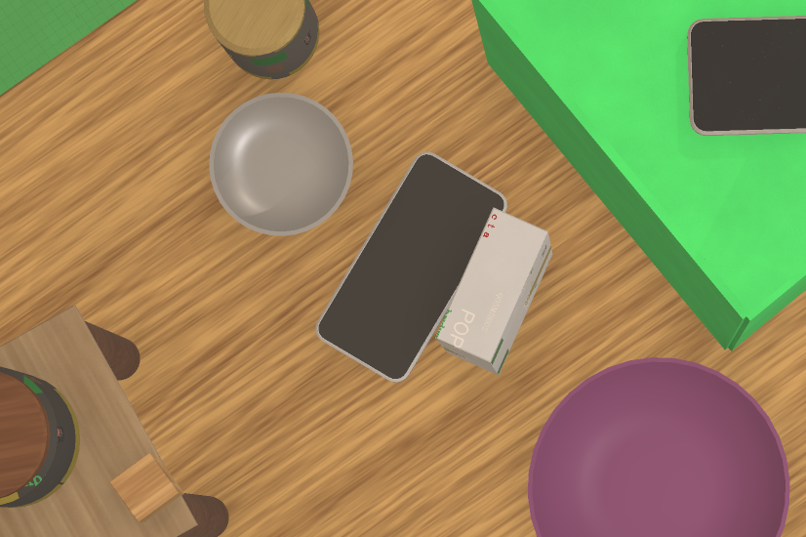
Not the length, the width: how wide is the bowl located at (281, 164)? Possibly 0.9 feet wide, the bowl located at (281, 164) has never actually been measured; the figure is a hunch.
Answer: 0.3 feet
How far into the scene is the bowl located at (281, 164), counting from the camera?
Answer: 7.6 feet
